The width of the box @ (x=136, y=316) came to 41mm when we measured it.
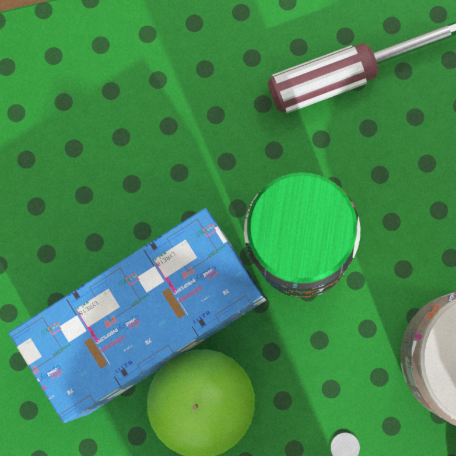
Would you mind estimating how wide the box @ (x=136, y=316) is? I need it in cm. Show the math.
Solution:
Real size = 4.1 cm (from the question)
Answer: 4.1 cm
